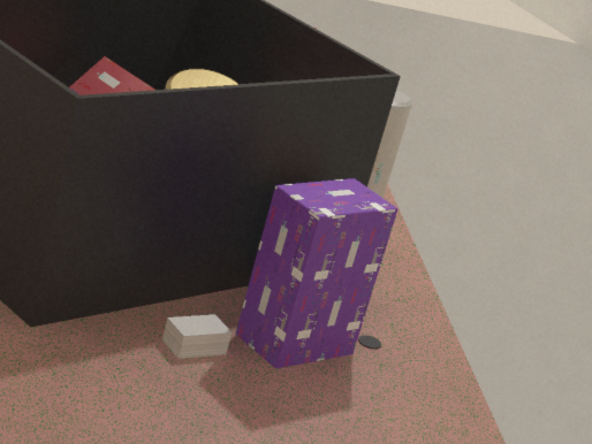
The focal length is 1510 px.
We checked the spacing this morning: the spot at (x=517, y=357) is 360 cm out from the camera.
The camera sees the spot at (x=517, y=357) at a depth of 360 cm.
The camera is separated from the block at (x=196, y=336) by 134 cm.
